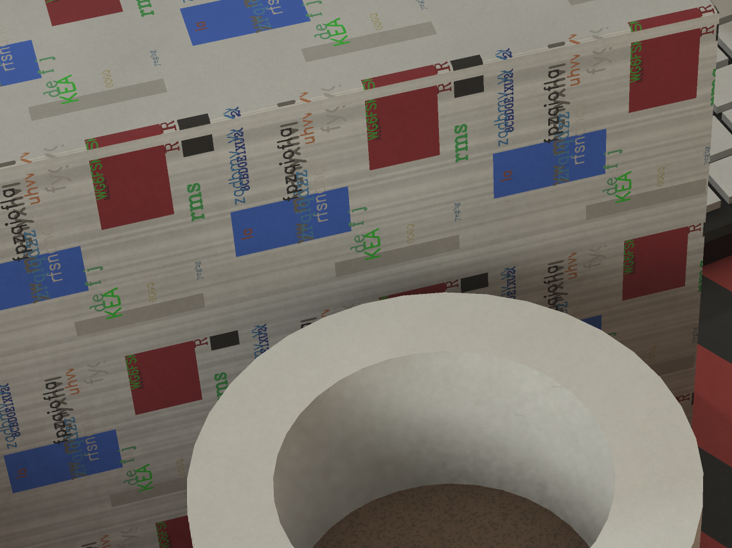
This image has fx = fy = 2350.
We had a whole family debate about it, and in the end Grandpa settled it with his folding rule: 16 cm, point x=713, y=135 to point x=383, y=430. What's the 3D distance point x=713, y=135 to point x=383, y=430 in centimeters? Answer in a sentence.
The Euclidean distance from point x=713, y=135 to point x=383, y=430 measures 16 cm.
